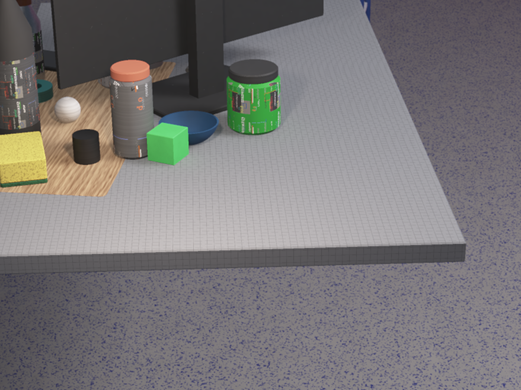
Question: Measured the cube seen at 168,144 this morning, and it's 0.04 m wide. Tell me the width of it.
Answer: 0.04 m.

